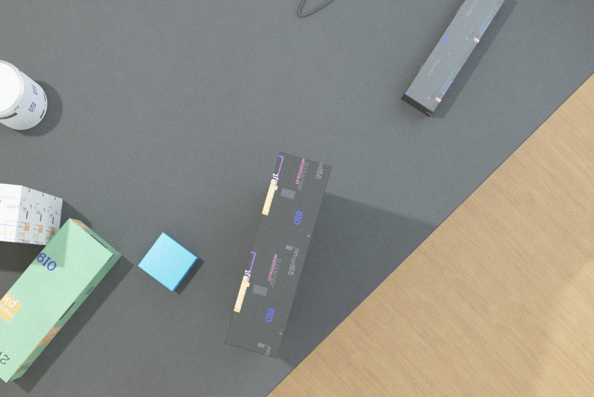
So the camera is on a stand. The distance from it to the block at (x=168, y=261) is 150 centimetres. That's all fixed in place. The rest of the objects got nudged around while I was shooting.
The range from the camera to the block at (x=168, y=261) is 150 centimetres.
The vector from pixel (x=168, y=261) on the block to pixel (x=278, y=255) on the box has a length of 37.3 centimetres.
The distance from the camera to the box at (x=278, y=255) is 117.3 centimetres.
